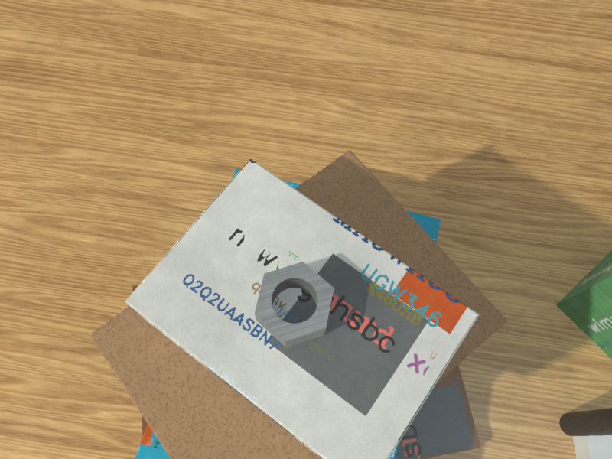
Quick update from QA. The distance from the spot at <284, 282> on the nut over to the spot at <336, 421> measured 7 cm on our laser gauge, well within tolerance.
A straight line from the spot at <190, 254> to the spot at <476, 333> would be 17 cm long.
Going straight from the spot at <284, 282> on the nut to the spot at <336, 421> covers 7 cm.
